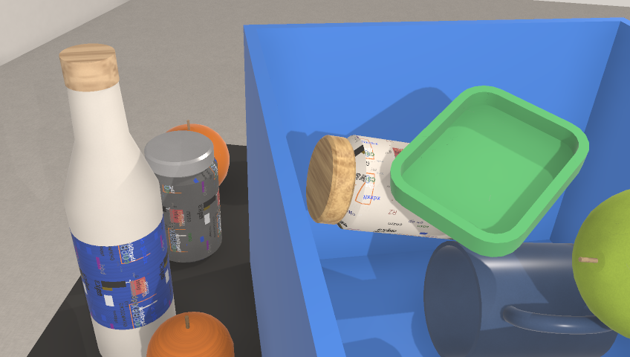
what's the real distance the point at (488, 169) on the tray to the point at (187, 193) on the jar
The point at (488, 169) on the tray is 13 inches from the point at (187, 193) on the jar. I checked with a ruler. 13 inches
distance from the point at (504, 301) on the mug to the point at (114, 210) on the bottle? about 12.8 inches
